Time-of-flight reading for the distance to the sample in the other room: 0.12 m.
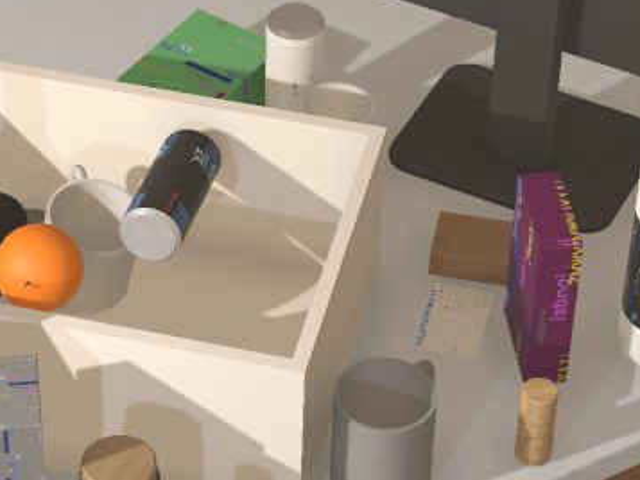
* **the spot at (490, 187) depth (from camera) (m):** 2.4
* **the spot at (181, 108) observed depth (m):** 2.3
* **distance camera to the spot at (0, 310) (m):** 2.1
